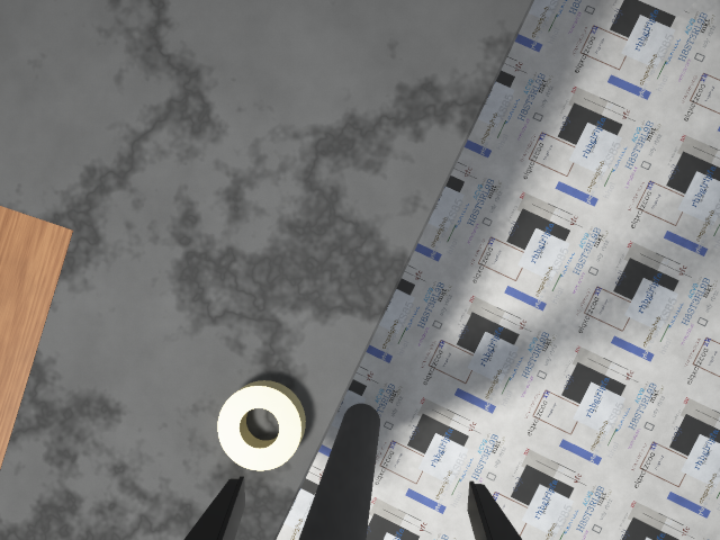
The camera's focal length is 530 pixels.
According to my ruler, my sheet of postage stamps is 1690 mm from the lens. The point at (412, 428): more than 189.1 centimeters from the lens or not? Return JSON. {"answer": false}
